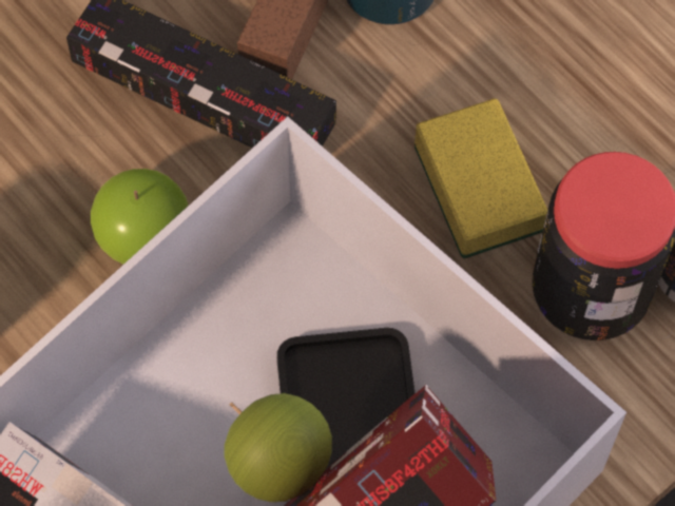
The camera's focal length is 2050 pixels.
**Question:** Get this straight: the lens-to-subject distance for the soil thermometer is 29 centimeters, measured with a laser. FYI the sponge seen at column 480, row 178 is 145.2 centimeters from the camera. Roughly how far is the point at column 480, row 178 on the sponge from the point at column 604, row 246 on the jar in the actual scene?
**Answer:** 15.9 centimeters

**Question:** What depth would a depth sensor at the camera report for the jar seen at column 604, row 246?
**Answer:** 131.8 centimeters

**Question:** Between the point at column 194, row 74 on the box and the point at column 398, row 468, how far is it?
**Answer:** 42 centimeters

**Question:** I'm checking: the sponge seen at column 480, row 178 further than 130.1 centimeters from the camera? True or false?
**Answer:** true

